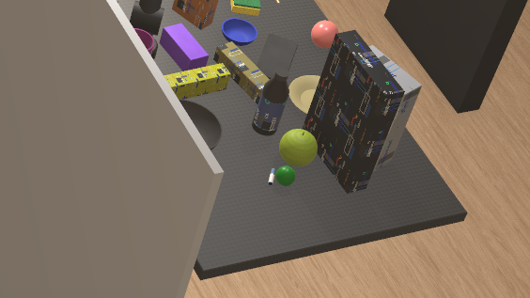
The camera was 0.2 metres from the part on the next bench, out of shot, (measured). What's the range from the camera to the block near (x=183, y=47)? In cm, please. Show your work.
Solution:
True size ≈ 12.1 cm
Opposite edges: (165, 27), (198, 67)
Size in the image = √((198 - 165)² + (67 - 27)²) = 52 px
Focal length ≈ 1740 px
Depth = focal length × true size / size in the image = 1740 × 12.1 / 52 = 404.9 cm
